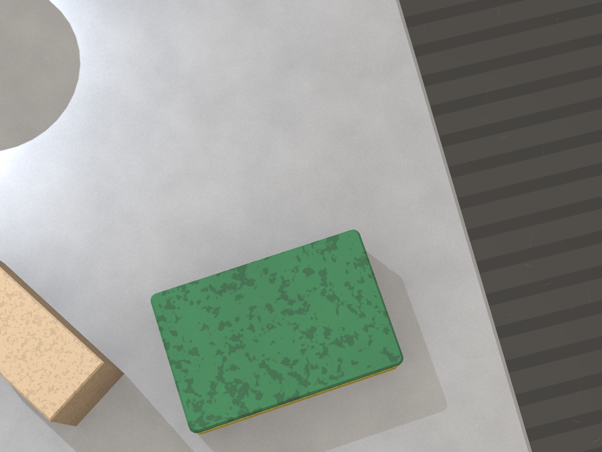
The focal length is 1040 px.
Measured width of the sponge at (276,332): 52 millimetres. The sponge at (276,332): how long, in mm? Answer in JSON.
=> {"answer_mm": 79}
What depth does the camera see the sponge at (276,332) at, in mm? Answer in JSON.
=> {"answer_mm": 369}
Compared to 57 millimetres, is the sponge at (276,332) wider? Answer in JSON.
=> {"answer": false}
